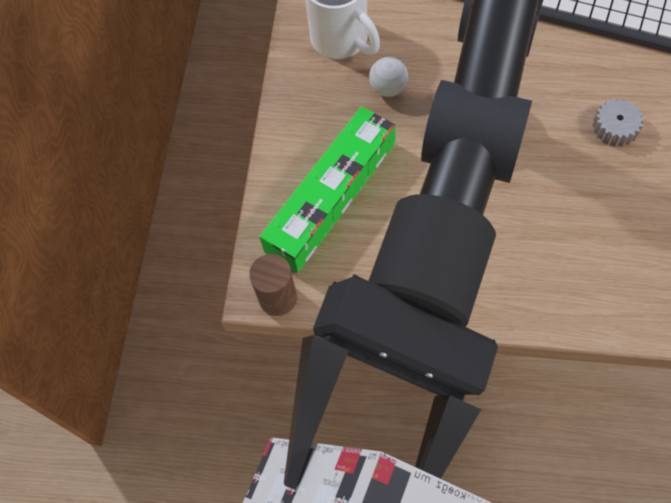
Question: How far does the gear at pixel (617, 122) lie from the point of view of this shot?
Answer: around 0.867 metres

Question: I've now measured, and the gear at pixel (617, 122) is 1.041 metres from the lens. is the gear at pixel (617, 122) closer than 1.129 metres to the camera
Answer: yes

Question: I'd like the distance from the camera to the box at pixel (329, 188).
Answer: around 0.997 metres

